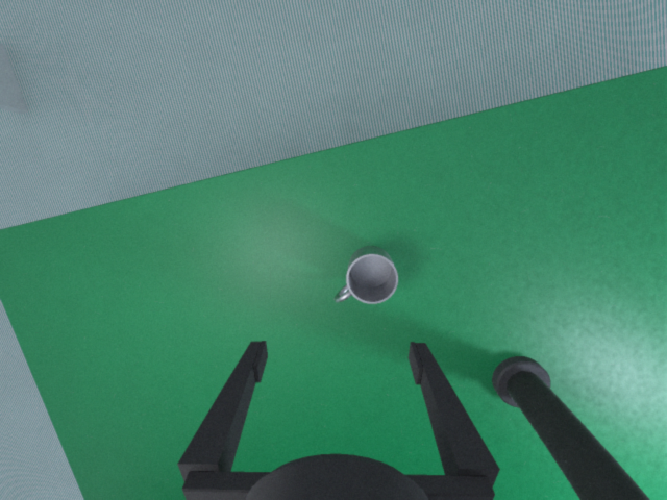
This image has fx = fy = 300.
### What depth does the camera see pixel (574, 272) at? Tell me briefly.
Estimated at 49.4 cm.

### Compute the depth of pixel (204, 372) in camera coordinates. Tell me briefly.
59.2 cm.

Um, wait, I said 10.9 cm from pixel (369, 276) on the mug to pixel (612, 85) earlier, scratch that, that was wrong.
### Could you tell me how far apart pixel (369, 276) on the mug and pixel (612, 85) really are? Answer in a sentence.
It's about 46 cm.

